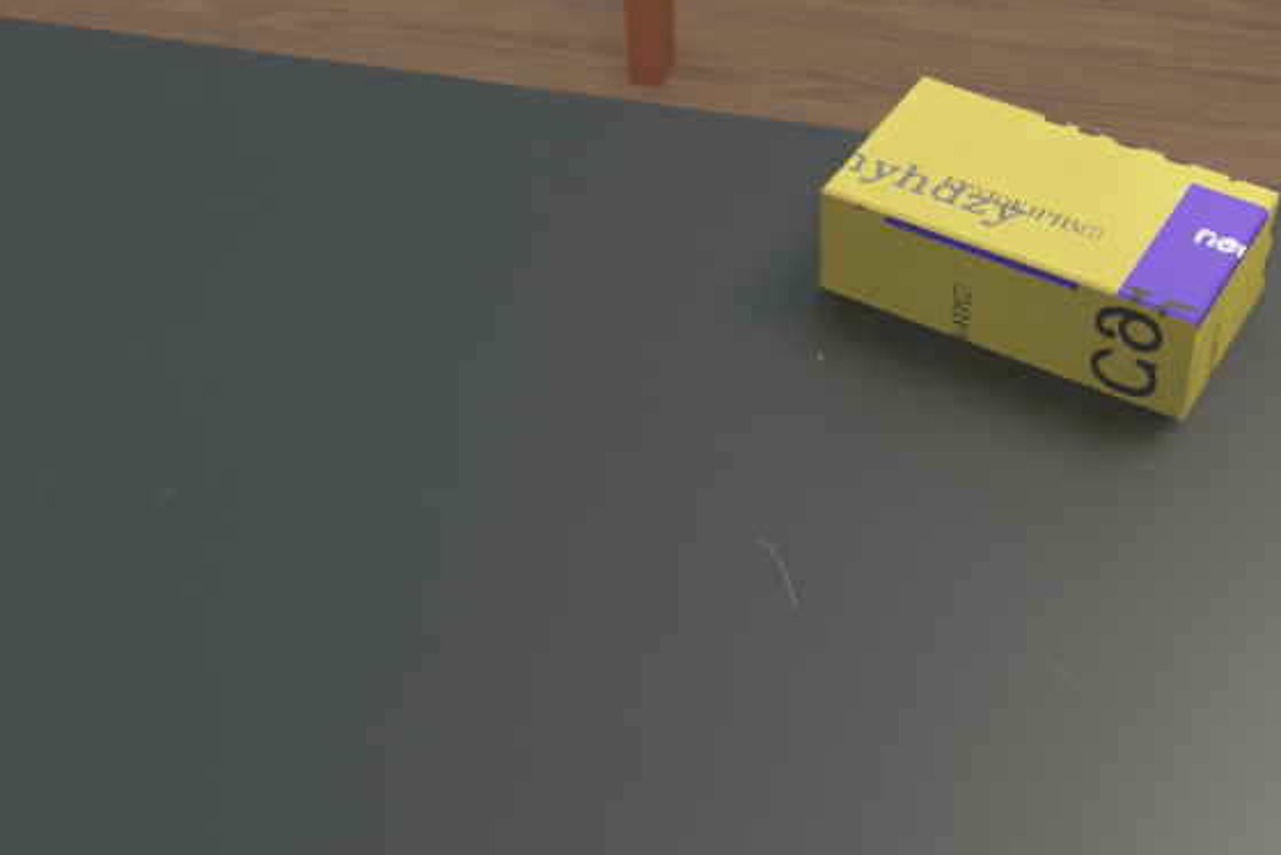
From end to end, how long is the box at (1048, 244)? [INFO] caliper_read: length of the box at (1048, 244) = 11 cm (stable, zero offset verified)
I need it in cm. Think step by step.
True size = 11.0 cm (given)
There's nothing to calculate: the length is 11.0 cm.
